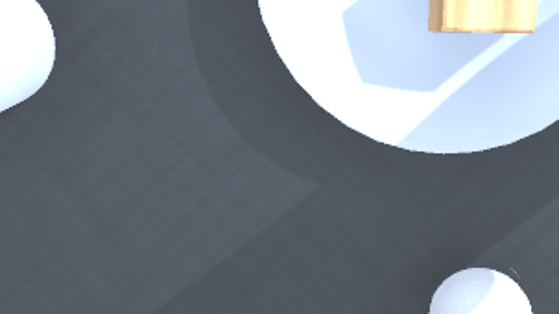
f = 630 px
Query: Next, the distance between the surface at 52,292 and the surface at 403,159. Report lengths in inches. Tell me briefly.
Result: Roughly 6.7 inches.
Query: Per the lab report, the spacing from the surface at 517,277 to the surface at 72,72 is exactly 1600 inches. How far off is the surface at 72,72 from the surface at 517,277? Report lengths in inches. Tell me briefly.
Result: I think there's been a mix-up: it looks like 8.5 inches, not 1600 inches.
